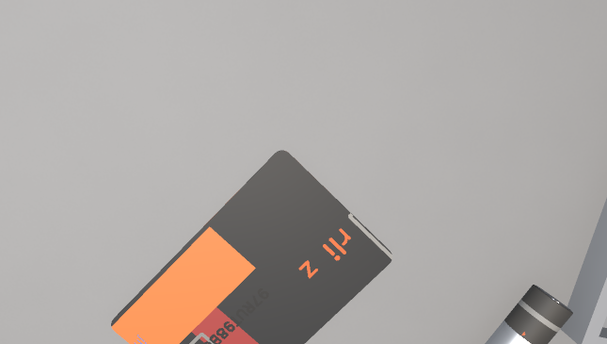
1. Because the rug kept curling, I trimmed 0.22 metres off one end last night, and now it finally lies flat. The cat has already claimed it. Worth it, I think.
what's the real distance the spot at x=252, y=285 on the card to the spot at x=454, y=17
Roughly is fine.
0.11 metres.
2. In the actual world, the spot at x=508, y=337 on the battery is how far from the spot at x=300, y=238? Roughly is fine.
0.08 metres.
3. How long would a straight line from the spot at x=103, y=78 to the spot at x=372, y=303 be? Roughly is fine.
0.12 metres.
